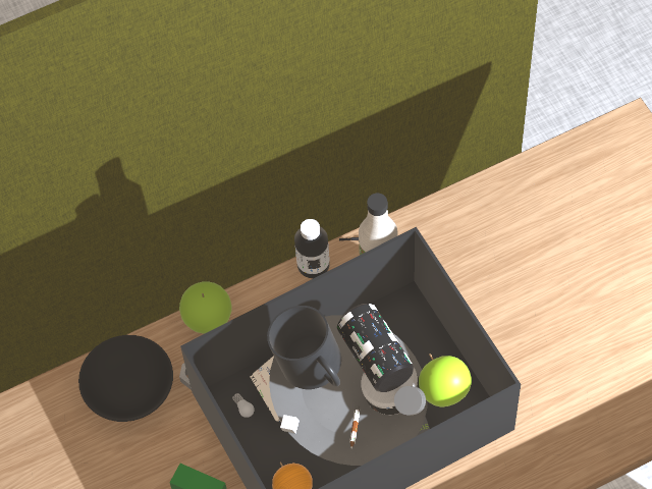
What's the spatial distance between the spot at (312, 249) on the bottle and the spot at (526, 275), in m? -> About 0.35 meters.
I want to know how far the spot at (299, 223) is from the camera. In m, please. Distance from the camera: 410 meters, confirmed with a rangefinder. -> That 410 meters doesn't fit this picture. I'd estimate 3.61 meters.
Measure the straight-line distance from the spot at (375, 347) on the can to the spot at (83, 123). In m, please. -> Looks like 0.67 meters.
